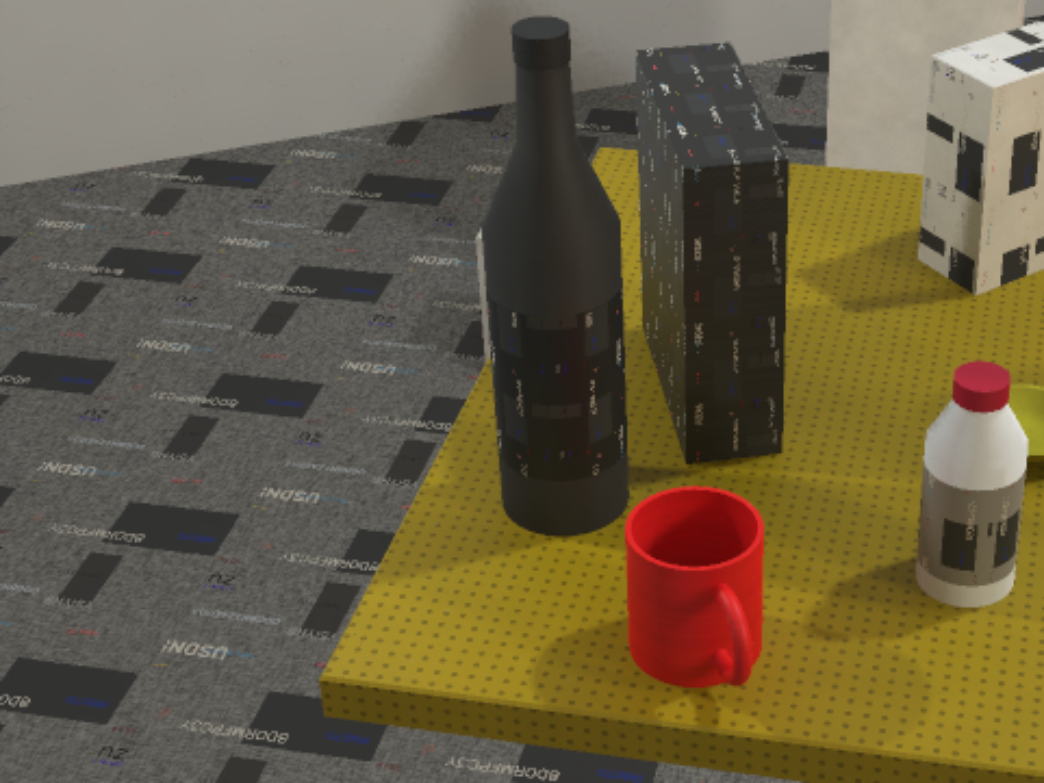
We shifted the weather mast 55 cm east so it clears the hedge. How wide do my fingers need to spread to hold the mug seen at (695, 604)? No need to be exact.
7 cm.

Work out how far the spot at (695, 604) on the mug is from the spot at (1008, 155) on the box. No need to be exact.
46 cm.

